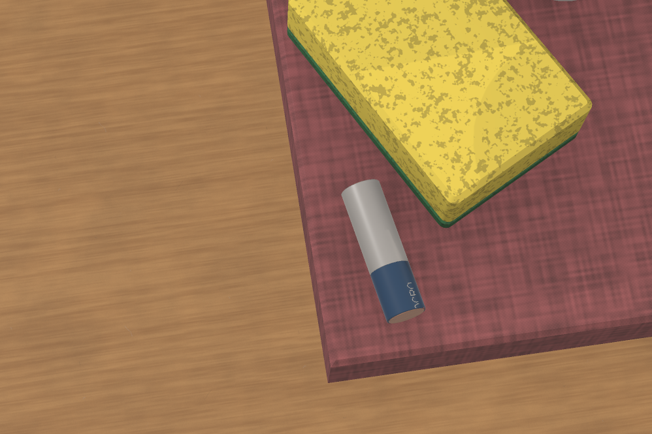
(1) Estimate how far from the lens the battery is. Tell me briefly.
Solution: 0.543 metres or so.
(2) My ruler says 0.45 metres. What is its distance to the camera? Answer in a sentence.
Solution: It's 0.45 metres, as stated.
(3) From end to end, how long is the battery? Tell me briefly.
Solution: 0.042 metres.
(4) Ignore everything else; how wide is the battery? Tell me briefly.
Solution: 0.011 metres wide.
